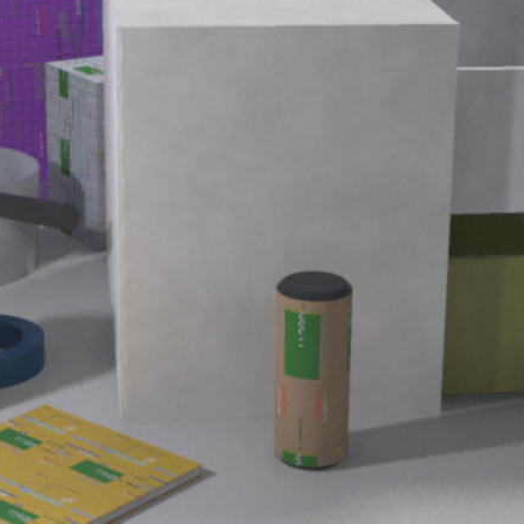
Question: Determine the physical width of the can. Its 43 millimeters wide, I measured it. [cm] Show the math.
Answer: Actual span ≈ 4.3 cm (from the question)
So the width is 4.3 cm.
